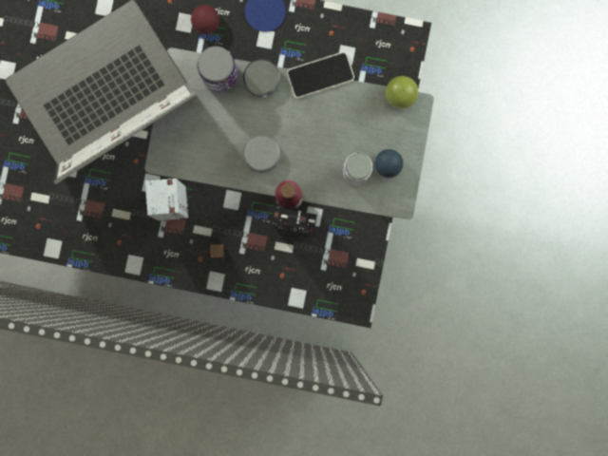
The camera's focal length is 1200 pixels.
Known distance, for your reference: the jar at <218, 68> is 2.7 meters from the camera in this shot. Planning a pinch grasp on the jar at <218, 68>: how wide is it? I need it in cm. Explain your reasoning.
Distance ≈ 270.0 cm, as given
Endpoints: (201, 77), (234, 61)
Span in pixels = √((234 − 201)² + (77 − 61)²) = 37 px
Real span = distance × span in pixels ÷ focal length = 270.0 × 37 ÷ 1200 = 8.3 cm
